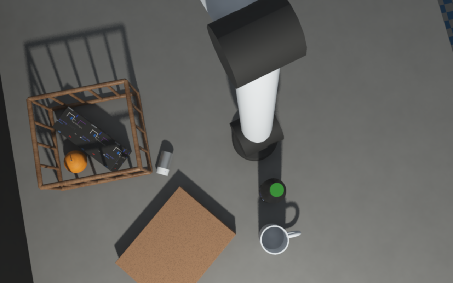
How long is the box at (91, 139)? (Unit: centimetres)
I'd say 20.2cm.
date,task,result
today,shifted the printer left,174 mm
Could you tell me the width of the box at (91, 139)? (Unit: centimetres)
7.1cm wide.
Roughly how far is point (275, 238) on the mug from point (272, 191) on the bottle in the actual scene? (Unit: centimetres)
Around 25.7cm.
